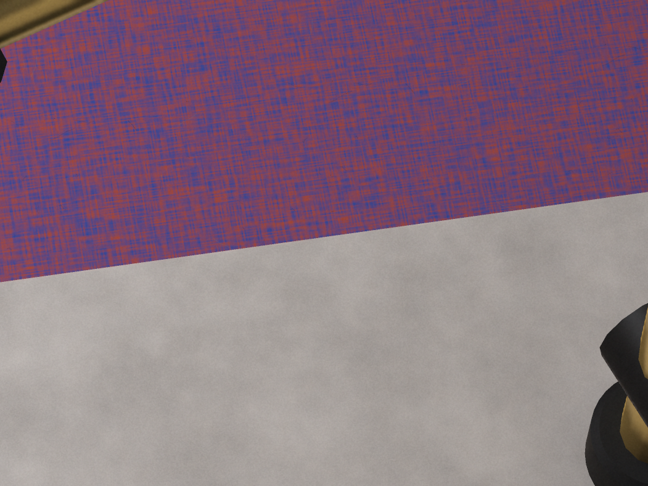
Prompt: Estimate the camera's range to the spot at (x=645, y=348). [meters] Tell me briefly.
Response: The depth is 1.82 metres.

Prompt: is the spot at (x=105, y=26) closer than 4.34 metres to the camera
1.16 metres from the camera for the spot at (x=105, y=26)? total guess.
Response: yes

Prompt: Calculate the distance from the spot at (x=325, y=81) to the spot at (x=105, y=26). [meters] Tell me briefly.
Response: Somewhere around 0.16 metres.

